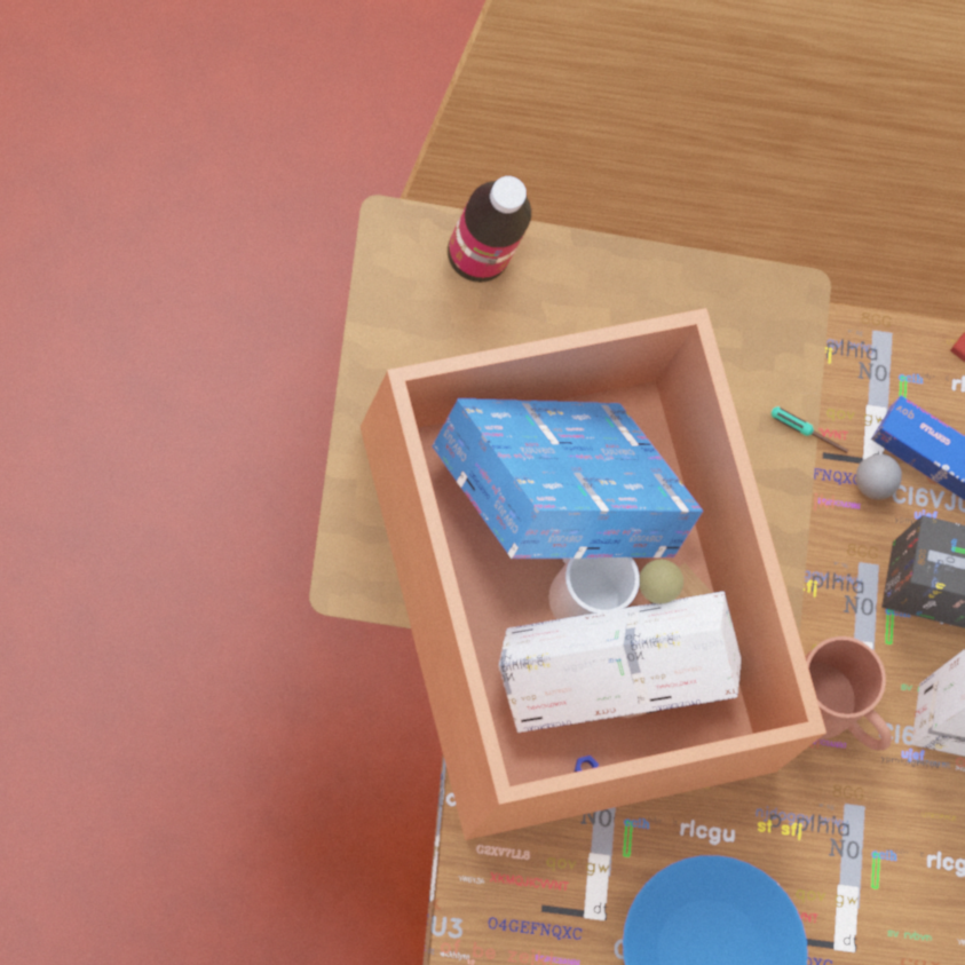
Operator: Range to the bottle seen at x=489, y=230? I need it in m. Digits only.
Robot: 3.21
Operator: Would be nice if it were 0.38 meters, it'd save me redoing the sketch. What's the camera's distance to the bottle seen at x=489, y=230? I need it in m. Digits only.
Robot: 3.21
